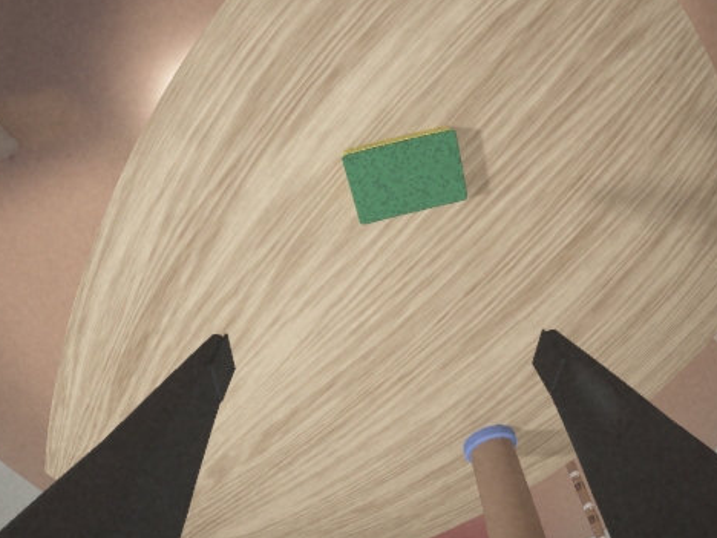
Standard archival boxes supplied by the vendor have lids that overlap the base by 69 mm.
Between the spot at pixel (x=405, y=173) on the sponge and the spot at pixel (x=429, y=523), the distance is 780 mm.
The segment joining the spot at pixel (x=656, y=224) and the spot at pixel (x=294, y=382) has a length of 522 mm.
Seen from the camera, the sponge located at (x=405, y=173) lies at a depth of 316 mm.
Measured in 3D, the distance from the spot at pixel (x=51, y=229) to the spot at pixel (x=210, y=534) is 1224 mm.
